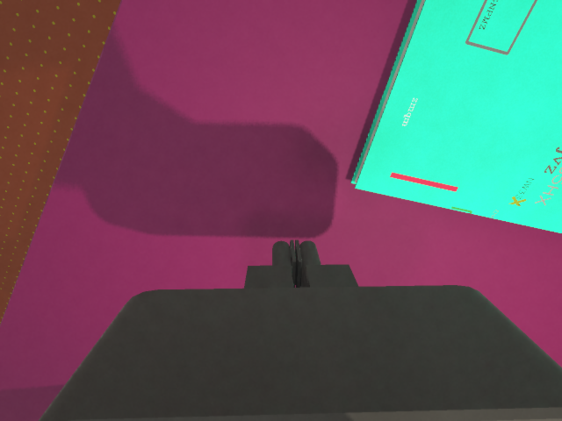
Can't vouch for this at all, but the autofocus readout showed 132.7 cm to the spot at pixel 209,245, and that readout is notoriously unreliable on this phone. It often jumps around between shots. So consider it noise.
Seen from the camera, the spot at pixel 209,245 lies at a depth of 18.5 cm.
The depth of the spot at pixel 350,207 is 16.8 cm.
